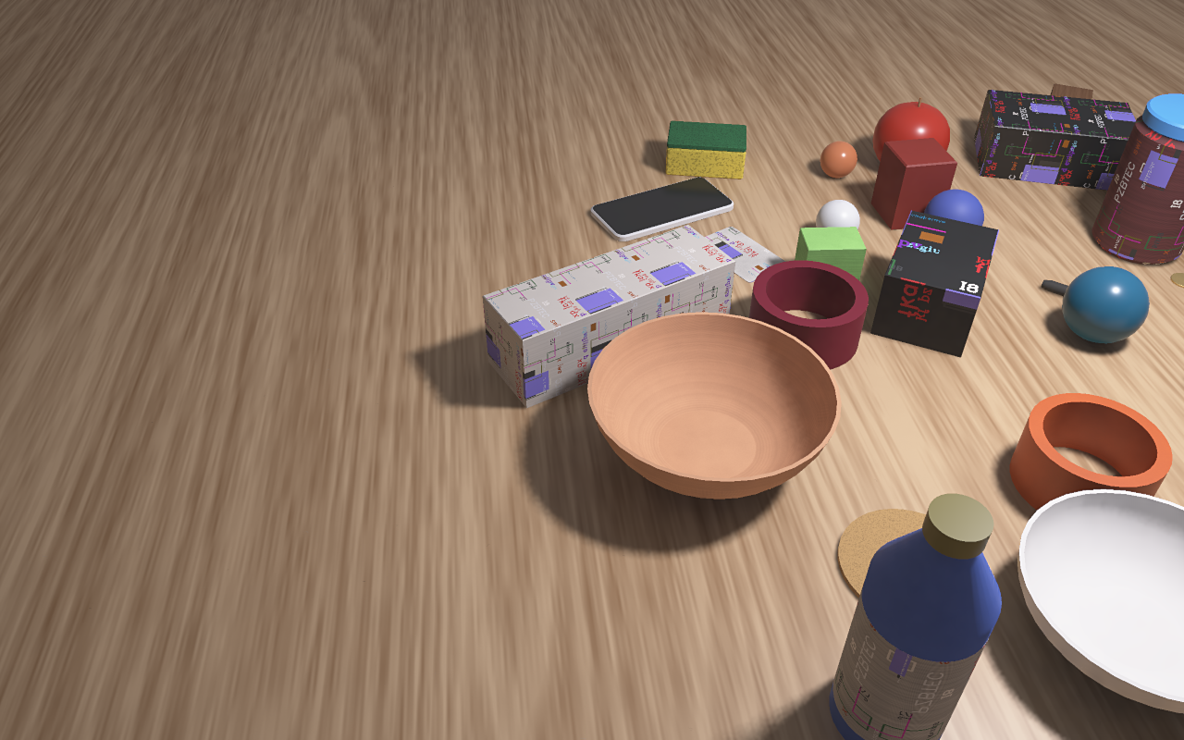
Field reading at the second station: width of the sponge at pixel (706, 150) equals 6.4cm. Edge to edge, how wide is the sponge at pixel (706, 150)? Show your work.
Actual size ≈ 6.4 cm, as given
No estimate is needed, so the answer is 6.4 cm.
